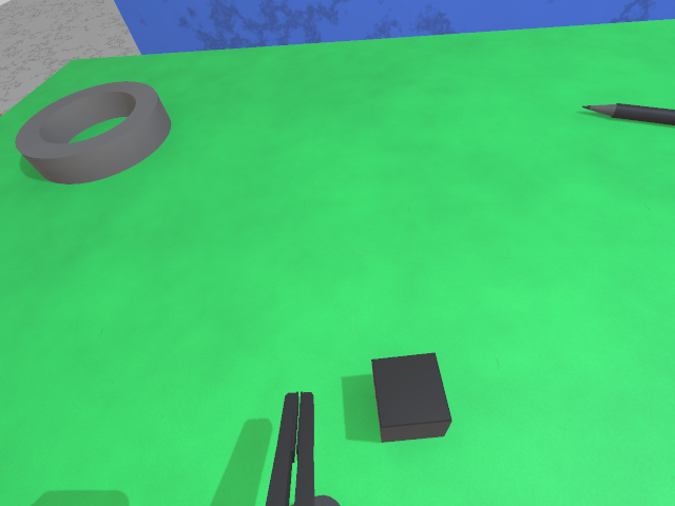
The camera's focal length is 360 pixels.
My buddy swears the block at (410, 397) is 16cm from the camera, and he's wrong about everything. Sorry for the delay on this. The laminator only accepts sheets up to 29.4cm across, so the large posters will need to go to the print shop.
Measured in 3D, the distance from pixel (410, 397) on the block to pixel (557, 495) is 6.1cm.
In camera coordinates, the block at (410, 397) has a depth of 12.8cm.
